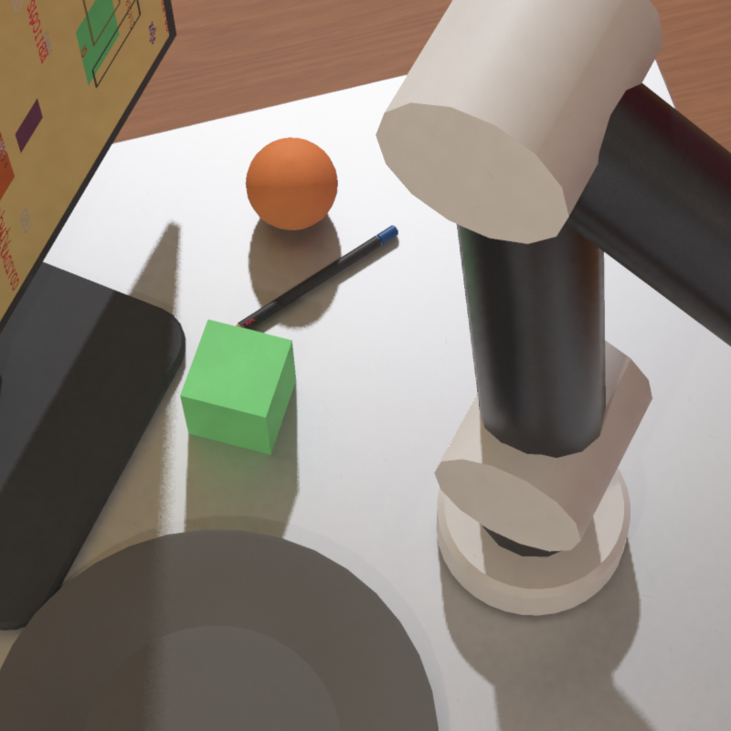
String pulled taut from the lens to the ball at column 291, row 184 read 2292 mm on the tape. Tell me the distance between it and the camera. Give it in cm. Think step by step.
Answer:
Distance = 229.2 cm (from the question)
There's nothing to calculate: the depth is 229.2 cm.
